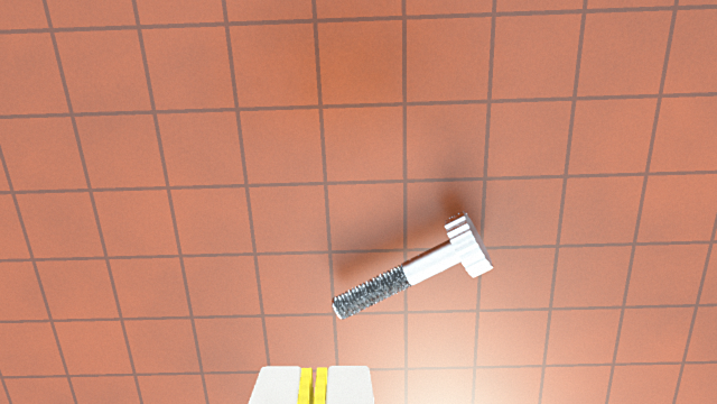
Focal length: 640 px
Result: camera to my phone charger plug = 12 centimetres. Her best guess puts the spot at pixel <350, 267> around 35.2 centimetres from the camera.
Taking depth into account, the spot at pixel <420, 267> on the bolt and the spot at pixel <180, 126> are 8.3 centimetres apart.
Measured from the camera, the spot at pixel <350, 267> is 21 centimetres away.
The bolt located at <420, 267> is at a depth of 19.4 centimetres.
